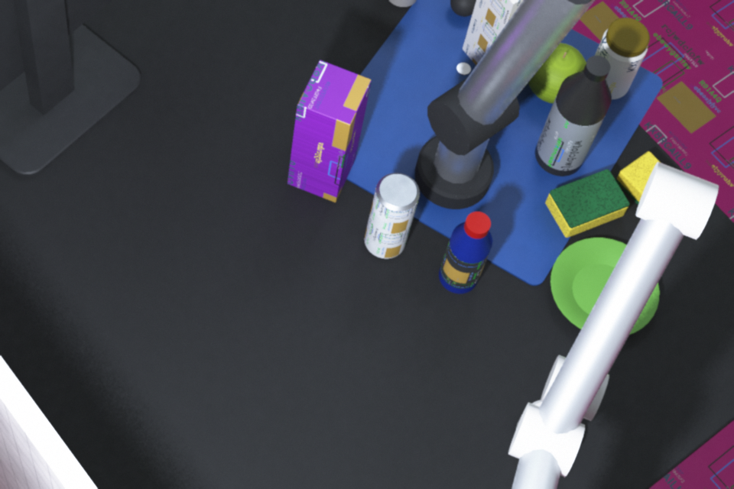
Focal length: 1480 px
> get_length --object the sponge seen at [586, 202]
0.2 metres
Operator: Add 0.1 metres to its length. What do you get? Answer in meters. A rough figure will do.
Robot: 0.3 metres
